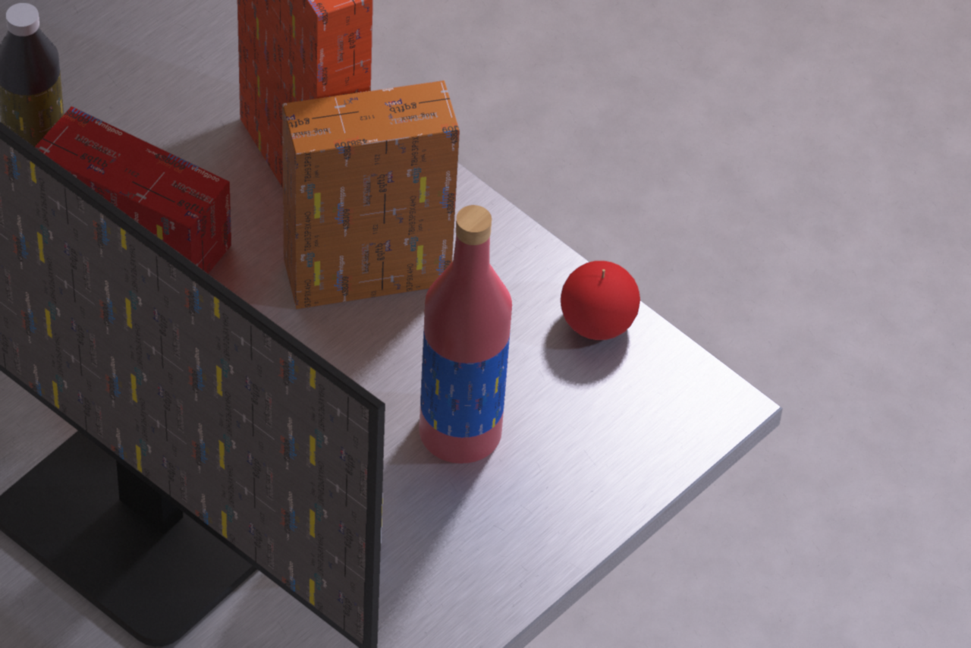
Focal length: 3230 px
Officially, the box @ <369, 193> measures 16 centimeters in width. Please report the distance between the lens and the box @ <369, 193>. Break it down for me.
Actual size ~ 16.0 cm (your figure)
Opposite edges: (283, 207), (455, 182)
Apparent size = sqrt((455 - 283)**2 + (207 - 182)**2) = 174 px
Distance from the camera = focal length * actual size / apparent size = 3230 * 16.0 / 174 = 297.0 cm
